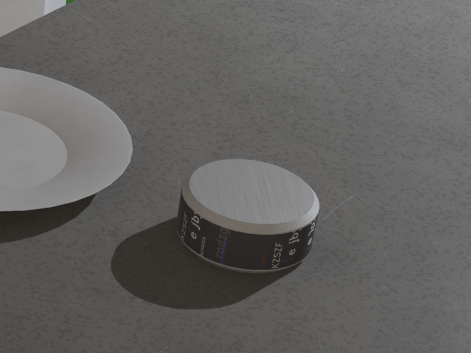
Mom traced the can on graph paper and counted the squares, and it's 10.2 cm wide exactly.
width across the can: 10.2 cm
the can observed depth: 129.9 cm
